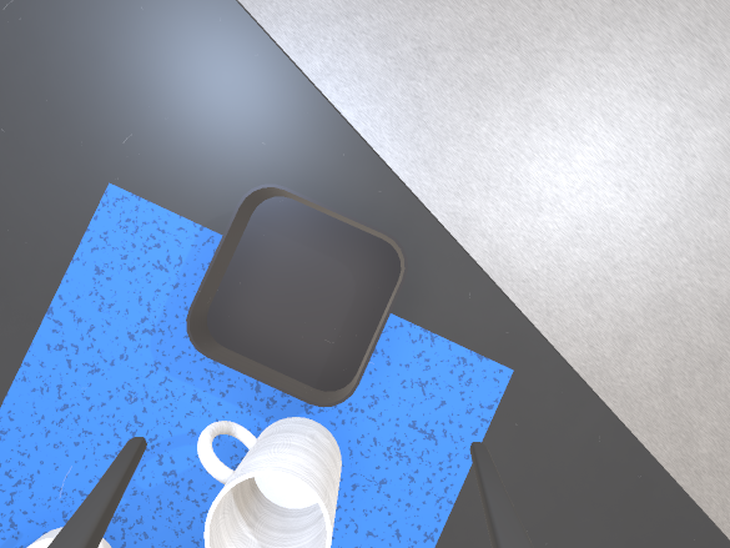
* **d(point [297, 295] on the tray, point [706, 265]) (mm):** 1090
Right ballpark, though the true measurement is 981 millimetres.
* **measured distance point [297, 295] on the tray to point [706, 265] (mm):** 981
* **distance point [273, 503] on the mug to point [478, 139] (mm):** 829
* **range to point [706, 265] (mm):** 949
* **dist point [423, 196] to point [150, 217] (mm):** 678
